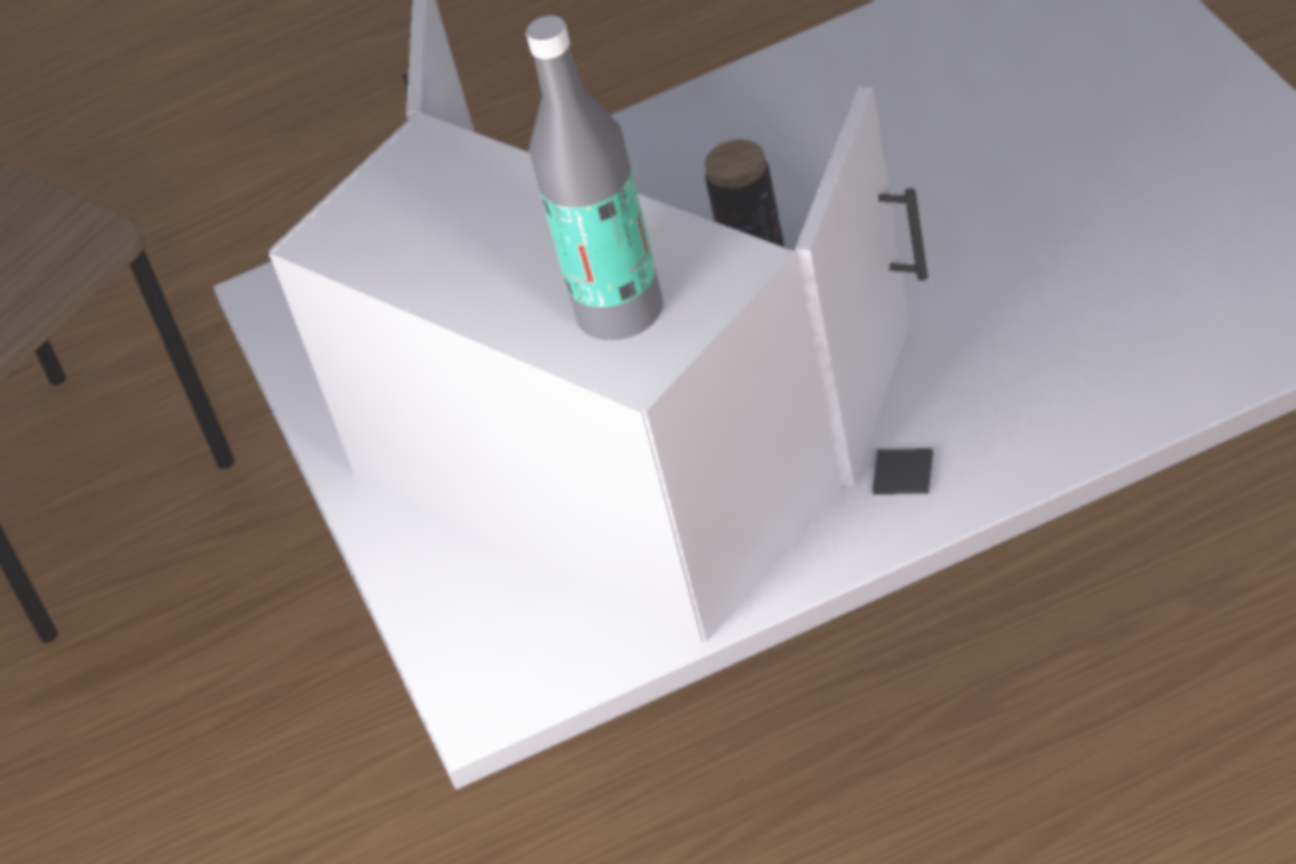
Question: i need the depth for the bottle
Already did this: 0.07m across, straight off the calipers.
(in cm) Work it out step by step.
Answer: True span ≈ 7.0 cm (as stated)
Edge pixels: (540, 188), (628, 166)
Span in pixels = √((628 - 540)² + (188 - 166)²) = 91 px
Focal length ≈ 2700 px
Distance from the camera = focal length × true span / span in pixels = 2700 × 7.0 / 91 = 207.7 cm
